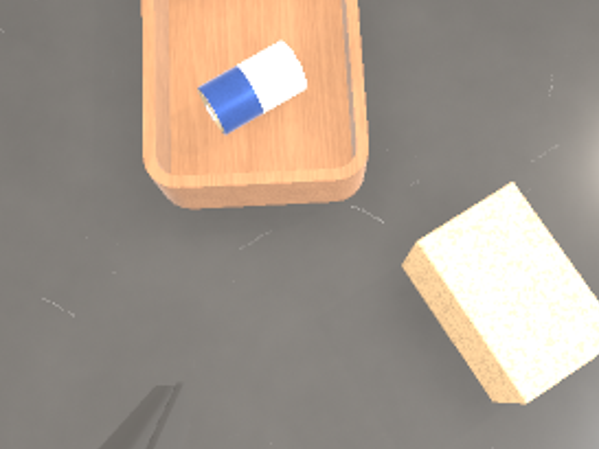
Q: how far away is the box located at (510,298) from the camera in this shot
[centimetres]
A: About 31 centimeters from the camera.
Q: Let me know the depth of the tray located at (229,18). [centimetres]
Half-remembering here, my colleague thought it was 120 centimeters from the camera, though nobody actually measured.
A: Roughly 43 centimeters from the viewpoint.
